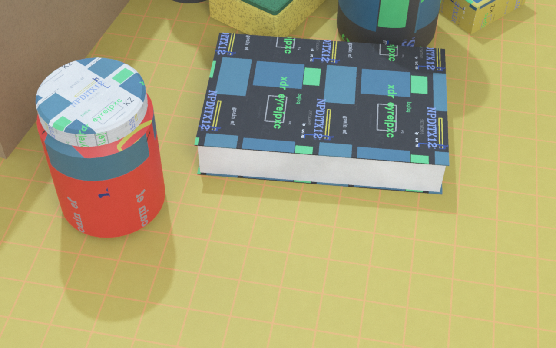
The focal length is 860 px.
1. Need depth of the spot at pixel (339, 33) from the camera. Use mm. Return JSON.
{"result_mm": 730}
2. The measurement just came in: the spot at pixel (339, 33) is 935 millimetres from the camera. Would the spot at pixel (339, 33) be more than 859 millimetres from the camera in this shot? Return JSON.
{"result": true}
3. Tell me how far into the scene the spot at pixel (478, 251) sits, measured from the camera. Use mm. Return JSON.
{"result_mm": 760}
